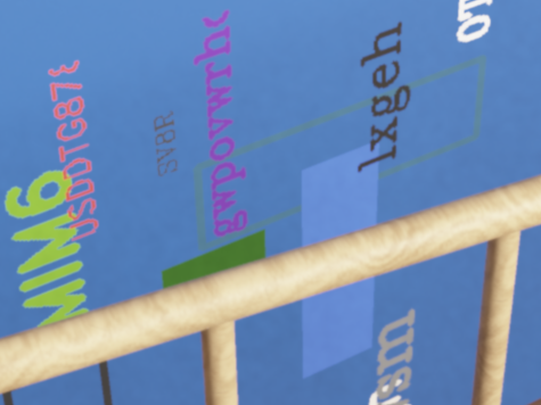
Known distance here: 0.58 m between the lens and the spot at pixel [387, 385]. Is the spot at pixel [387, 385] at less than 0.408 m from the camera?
no
